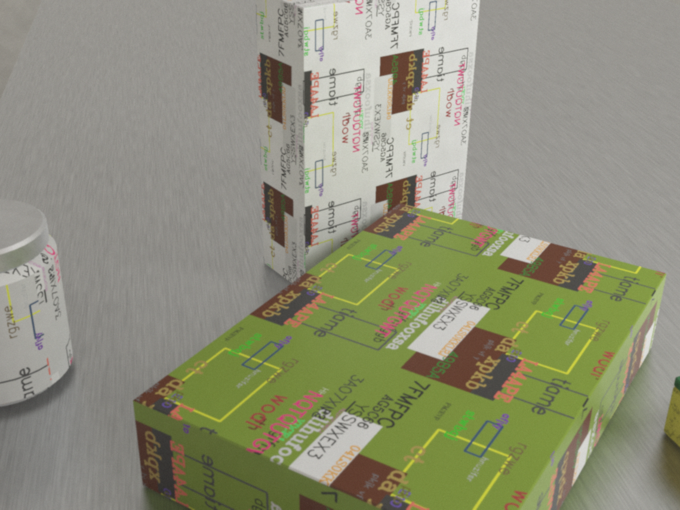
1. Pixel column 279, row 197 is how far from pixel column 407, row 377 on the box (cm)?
About 23.1 cm.
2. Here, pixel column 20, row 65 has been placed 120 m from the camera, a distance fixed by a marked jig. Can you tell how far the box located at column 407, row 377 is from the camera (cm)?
About 49.6 cm.
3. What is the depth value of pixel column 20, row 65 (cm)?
I think there's been a mix-up: it looks like 119.4 cm, not 120 m.
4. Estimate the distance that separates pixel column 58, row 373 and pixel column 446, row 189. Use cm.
About 33.2 cm.
